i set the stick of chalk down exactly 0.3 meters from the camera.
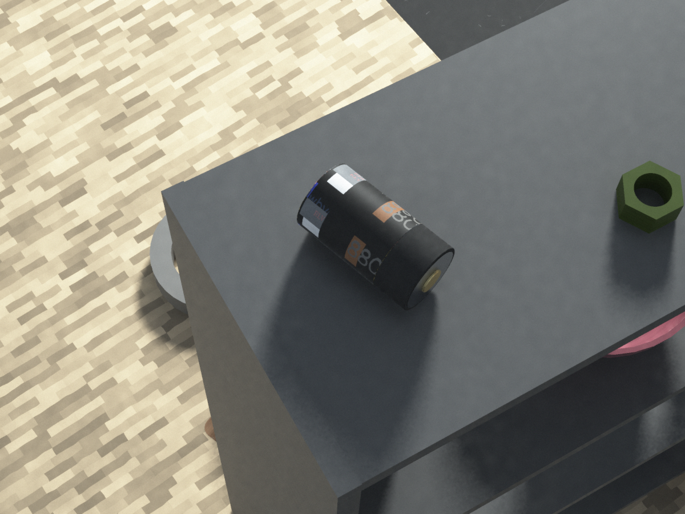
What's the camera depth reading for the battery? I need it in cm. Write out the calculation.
True span: about 6.6 cm
Endpoints: (311, 187), (436, 284)
Span in the image = sqrt((436 - 311)^2 + (284 - 187)^2) = 158 px
Focal length: about 1270 px
Depth = focal length * true span / span in the image = 1270 * 6.6 / 158 = 53.1 cm
